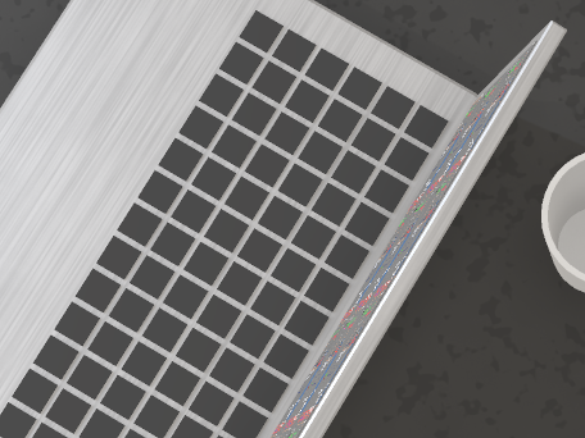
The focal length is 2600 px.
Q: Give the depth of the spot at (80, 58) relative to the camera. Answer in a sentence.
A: Seen from the camera, the spot at (80, 58) lies at a depth of 129.1 centimetres.
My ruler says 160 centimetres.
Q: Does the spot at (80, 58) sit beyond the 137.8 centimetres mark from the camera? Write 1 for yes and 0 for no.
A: 1
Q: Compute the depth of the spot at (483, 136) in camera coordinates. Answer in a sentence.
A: Along the camera's viewing axis, the spot at (483, 136) is 135.2 centimetres out.
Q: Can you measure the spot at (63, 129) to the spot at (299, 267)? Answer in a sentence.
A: Going straight from the spot at (63, 129) to the spot at (299, 267) covers 16.8 centimetres.
